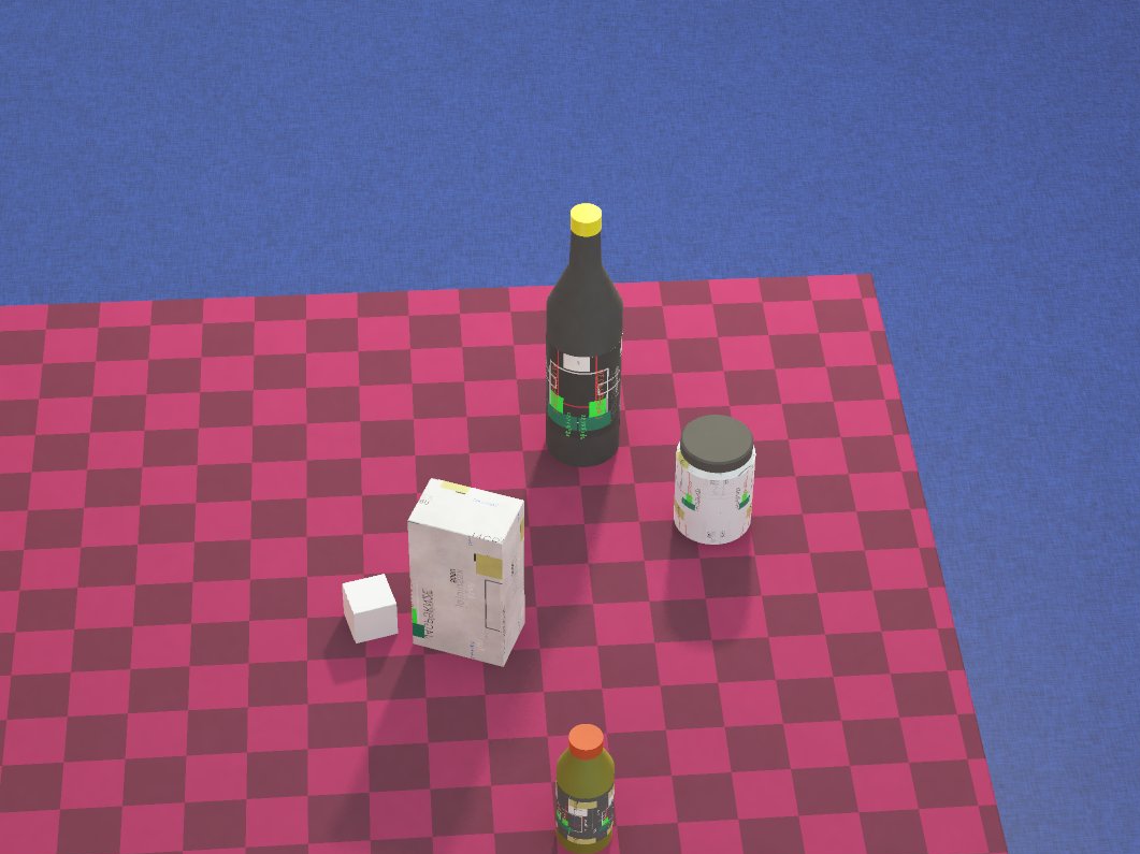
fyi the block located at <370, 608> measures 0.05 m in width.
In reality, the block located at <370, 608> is 0.05 m wide.
